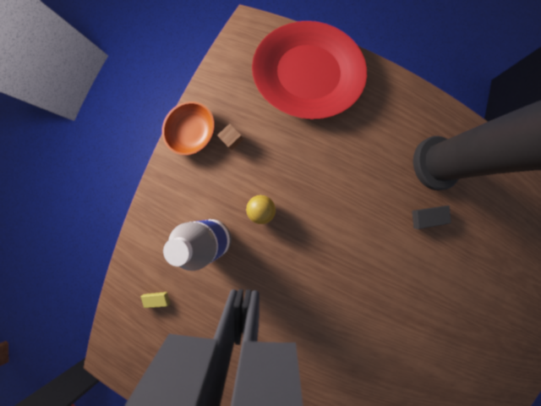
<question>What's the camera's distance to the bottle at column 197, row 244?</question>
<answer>roughly 310 mm</answer>
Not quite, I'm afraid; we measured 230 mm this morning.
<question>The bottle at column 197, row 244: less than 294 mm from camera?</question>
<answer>yes</answer>
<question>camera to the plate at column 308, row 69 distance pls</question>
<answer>roughly 314 mm</answer>
